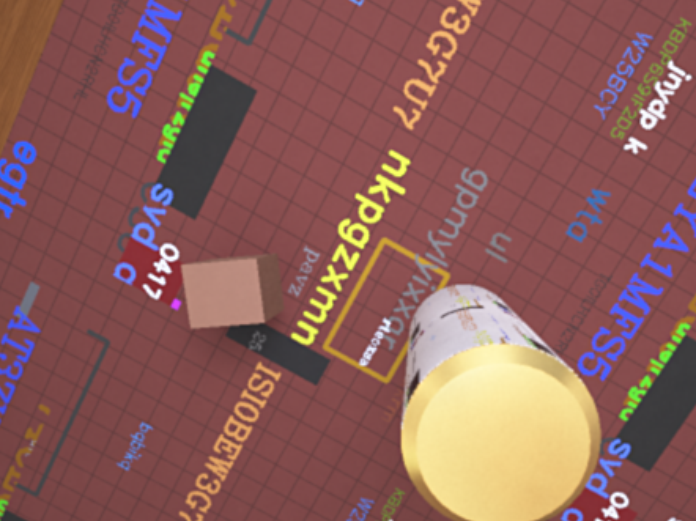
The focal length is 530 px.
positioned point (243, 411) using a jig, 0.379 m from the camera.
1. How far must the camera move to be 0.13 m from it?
0.249 m
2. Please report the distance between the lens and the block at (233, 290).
0.323 m
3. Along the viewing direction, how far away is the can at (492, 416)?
0.176 m
